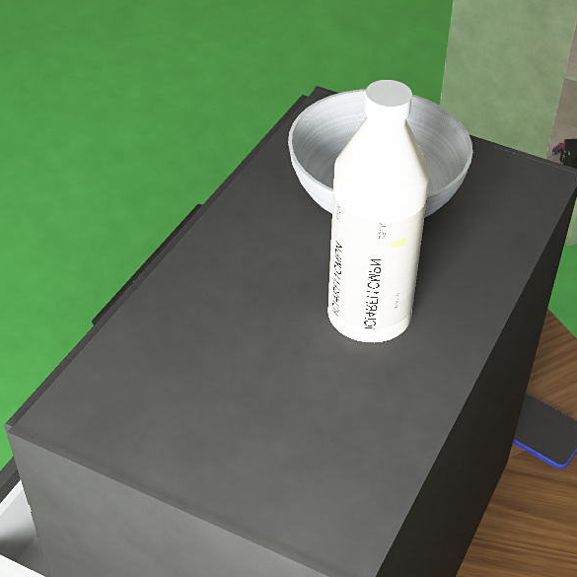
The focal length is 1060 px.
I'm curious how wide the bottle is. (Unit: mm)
63 millimetres
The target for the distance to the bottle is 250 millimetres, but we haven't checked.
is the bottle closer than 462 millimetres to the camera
no
